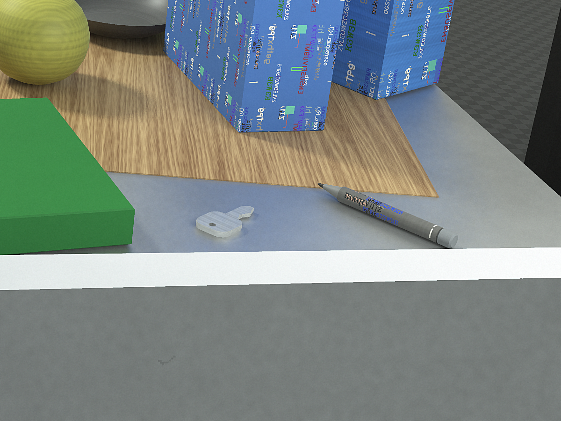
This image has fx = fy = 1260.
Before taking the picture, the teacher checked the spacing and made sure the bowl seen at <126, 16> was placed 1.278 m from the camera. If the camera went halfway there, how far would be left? 0.639 m.
